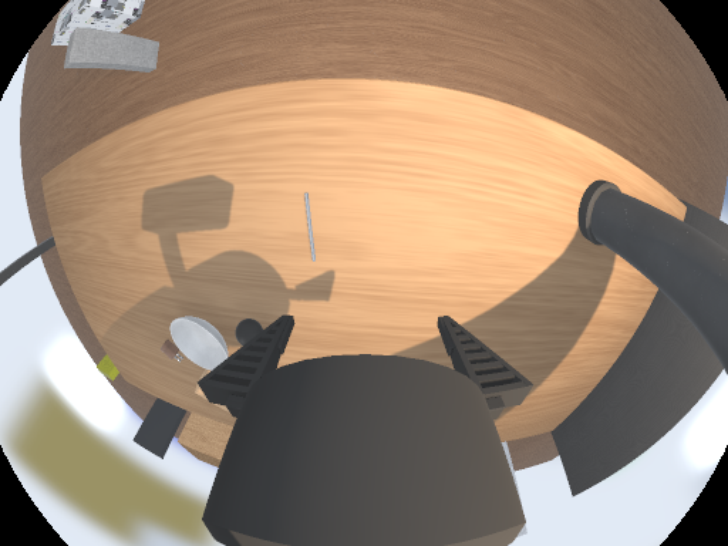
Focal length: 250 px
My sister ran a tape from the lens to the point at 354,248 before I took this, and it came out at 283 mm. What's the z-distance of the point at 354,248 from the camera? 283 mm
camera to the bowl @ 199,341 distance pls approximately 380 mm
